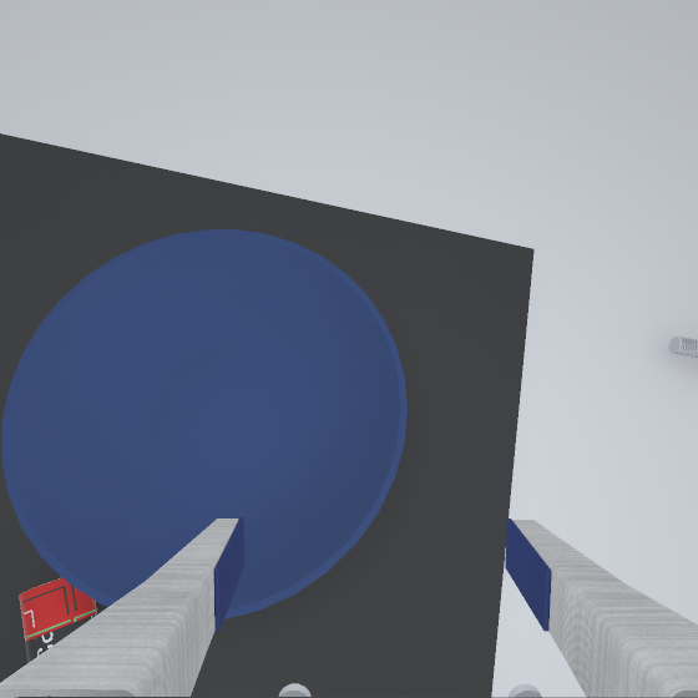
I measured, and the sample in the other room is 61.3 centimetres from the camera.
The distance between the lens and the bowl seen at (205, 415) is 23.9 centimetres.
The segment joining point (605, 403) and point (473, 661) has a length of 14.6 centimetres.
